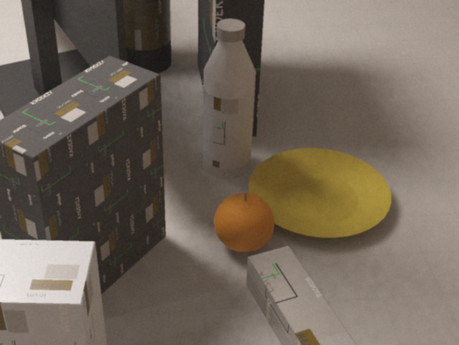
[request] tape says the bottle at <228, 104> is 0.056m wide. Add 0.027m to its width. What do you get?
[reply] That would be 0.083m.
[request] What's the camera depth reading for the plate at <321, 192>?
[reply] The camera is 0.86m from the plate at <321, 192>.
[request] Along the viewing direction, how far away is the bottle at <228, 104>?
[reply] Depth: 0.818m.
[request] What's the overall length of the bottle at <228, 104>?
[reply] It's 0.192m long.
